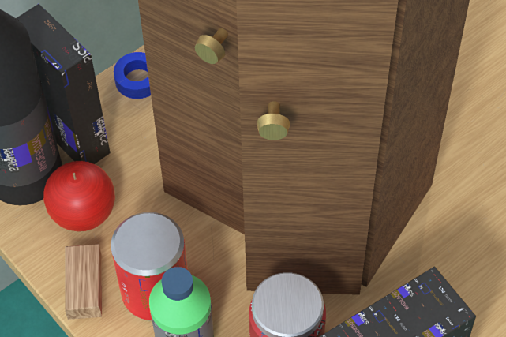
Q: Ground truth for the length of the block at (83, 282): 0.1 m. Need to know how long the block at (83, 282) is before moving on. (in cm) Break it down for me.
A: Real size ≈ 10.0 cm (as stated)
No estimate is needed, so the answer is 10.0 cm.
